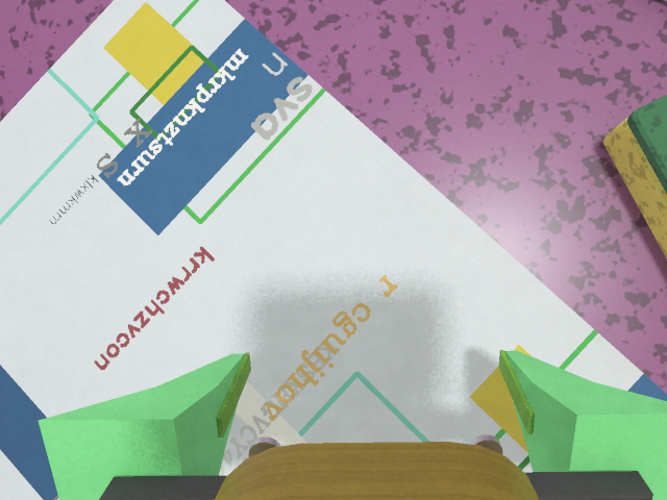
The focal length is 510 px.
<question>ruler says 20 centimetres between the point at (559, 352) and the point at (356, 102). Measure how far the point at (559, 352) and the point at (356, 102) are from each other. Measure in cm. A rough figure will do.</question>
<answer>20</answer>
